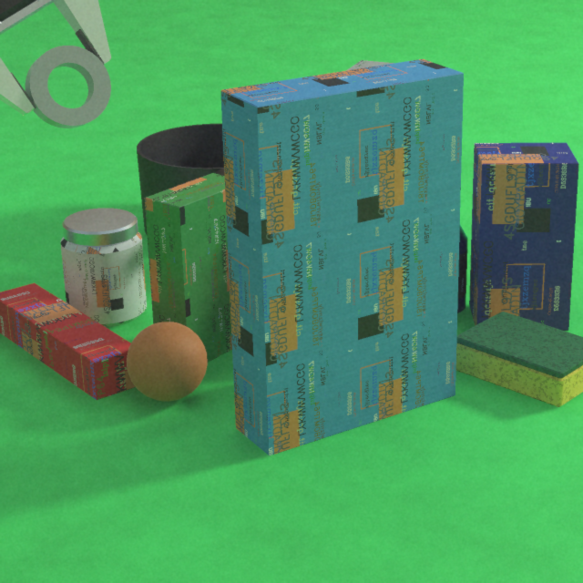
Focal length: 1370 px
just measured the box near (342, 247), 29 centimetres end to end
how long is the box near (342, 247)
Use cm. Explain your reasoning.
Physical span = 29.0 cm (from the question)
There's nothing to calculate: the length is 29.0 cm.
